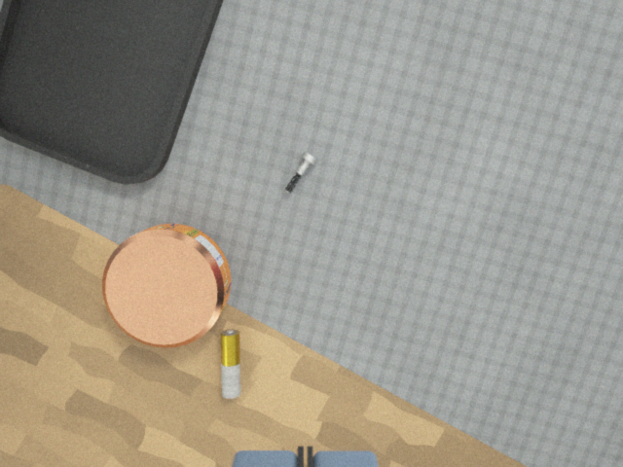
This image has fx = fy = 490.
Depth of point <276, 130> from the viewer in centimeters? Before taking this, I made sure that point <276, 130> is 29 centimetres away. 29 centimetres.
